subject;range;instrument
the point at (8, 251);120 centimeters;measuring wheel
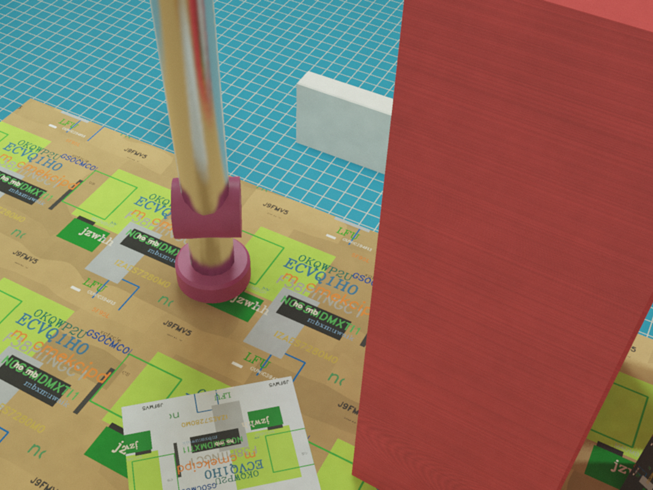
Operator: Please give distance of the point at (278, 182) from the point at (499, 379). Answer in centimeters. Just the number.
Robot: 205.2
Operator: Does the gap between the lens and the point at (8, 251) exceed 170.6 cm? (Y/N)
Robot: N
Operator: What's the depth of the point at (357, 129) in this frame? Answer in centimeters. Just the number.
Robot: 269.7
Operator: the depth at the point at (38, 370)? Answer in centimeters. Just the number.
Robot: 106.1
